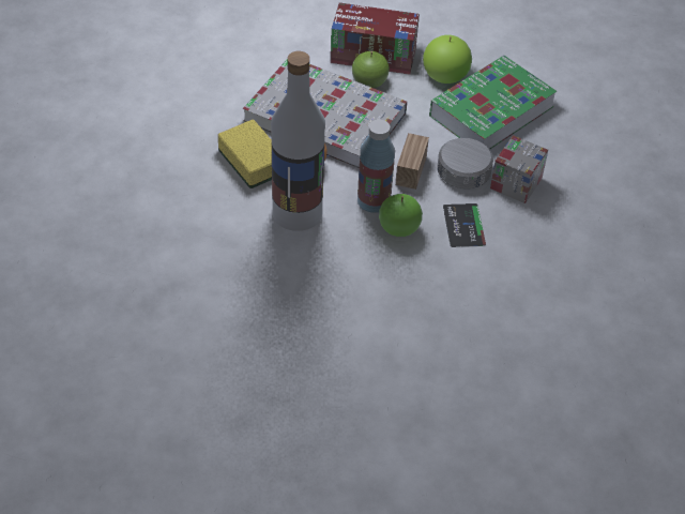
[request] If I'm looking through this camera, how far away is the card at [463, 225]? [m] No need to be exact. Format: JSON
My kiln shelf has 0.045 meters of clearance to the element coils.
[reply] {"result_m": 1.9}
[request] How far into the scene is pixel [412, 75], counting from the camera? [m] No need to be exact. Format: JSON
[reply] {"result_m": 2.1}
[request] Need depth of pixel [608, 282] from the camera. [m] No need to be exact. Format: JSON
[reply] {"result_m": 1.8}
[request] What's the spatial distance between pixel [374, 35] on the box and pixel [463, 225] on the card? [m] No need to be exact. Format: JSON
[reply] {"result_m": 0.4}
